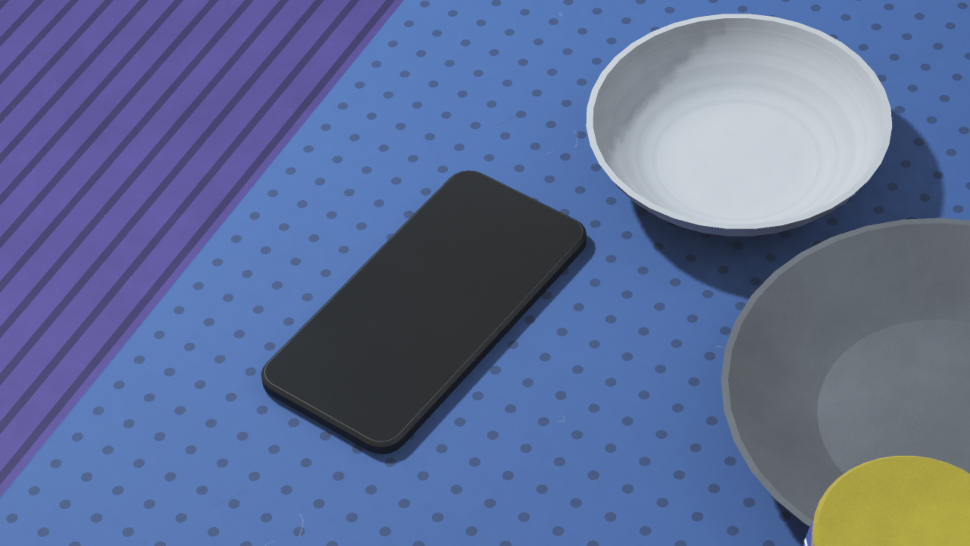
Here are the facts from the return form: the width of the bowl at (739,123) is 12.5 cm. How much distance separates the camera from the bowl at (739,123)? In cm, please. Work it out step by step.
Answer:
Physical size = 12.5 cm (given)
Edges: (586, 124), (891, 124)
Size in the image = 891 - 586 = 305 px
Focal length ≈ 2510 px
Distance from the camera = focal length * physical size / size in the image = 2510 * 12.5 / 305 = 102.9 cm
